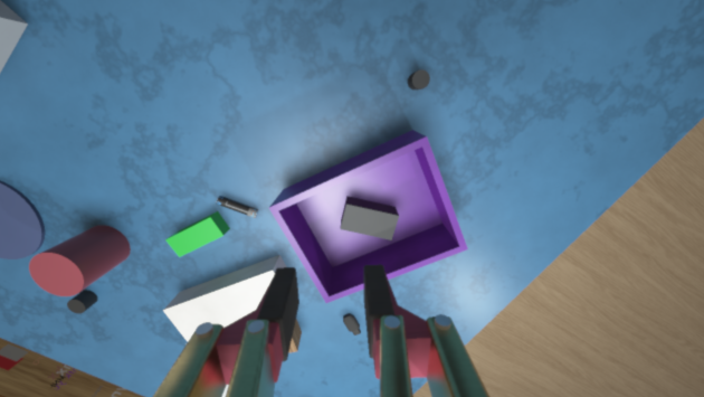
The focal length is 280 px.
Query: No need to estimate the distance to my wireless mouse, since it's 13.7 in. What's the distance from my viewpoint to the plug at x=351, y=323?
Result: approximately 14 in
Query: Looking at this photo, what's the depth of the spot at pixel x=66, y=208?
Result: approximately 12.3 in
